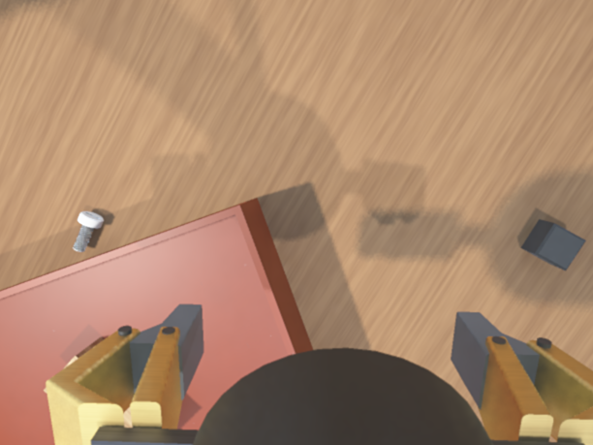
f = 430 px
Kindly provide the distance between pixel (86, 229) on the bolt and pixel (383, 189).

20.2 centimetres.

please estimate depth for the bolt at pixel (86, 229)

29.1 centimetres.

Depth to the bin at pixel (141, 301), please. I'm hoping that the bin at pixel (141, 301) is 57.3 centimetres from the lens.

30.3 centimetres.

